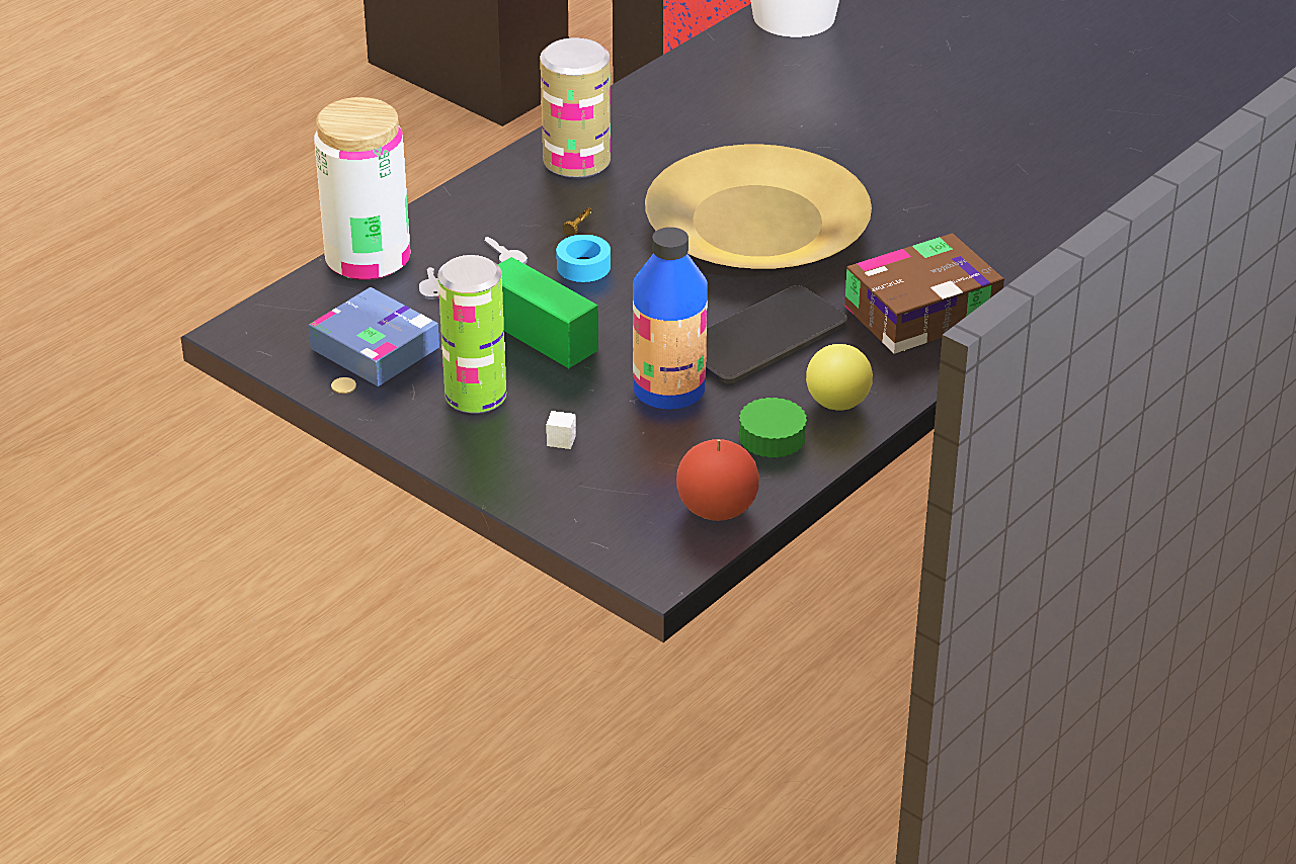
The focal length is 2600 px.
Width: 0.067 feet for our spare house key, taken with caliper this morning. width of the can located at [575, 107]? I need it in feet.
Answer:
0.2
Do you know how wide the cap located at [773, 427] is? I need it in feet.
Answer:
0.2
